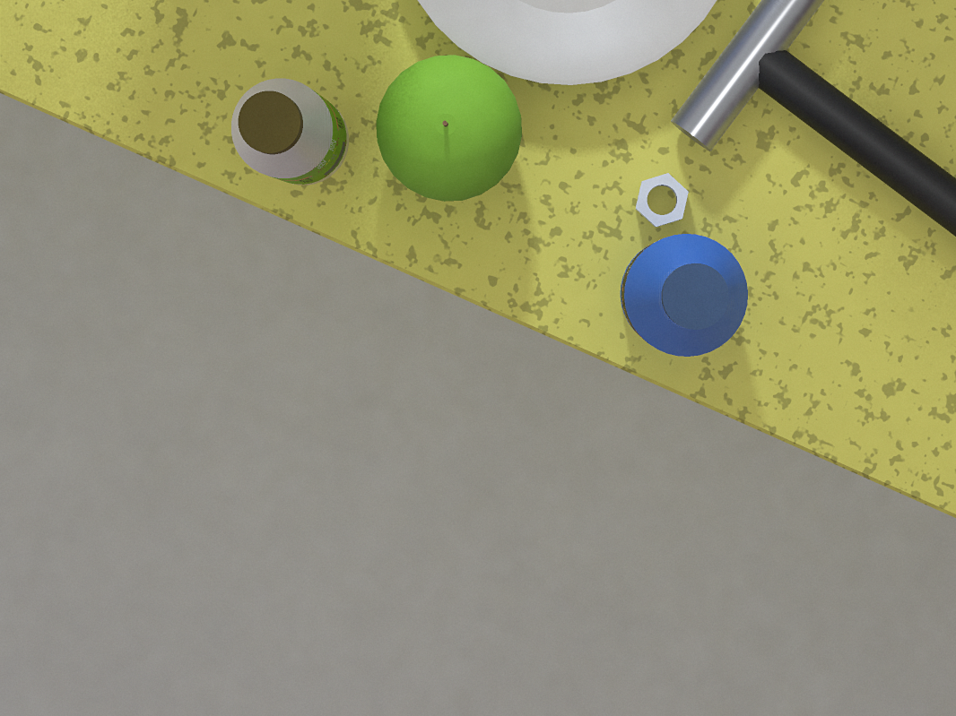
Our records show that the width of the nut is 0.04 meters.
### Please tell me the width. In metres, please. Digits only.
0.04

